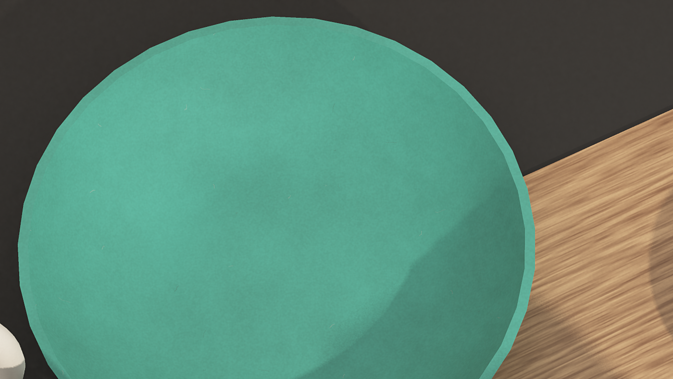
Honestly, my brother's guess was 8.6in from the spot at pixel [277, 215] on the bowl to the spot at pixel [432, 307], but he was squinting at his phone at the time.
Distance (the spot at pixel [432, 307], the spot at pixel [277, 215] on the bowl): 2.3in
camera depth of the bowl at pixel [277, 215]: 22.8in
